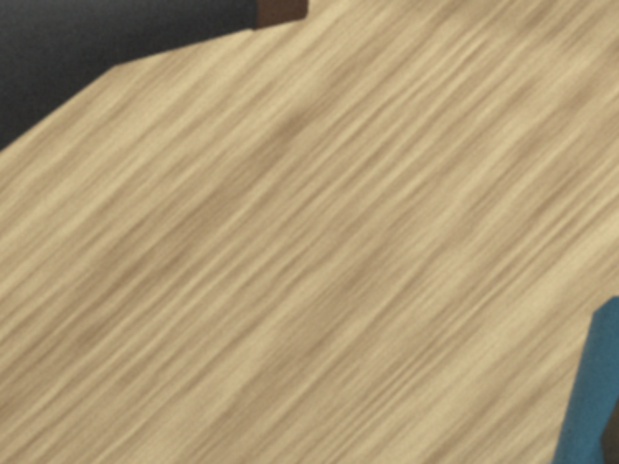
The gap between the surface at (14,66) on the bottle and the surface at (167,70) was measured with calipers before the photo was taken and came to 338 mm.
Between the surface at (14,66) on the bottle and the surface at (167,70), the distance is 338 mm.
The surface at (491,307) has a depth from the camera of 1204 mm.
